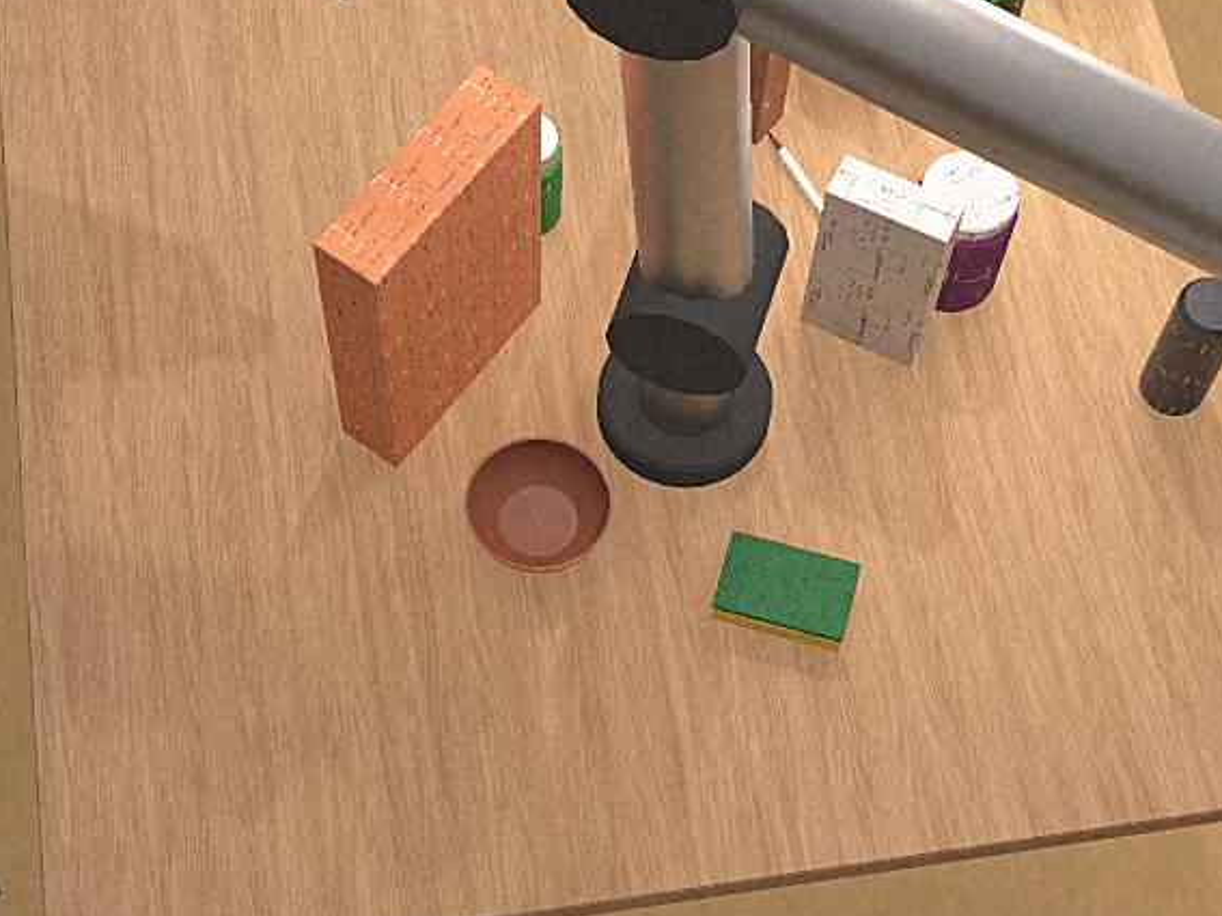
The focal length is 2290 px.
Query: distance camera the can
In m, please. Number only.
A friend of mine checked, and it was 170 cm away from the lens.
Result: 1.7
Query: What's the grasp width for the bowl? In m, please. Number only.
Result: 0.11
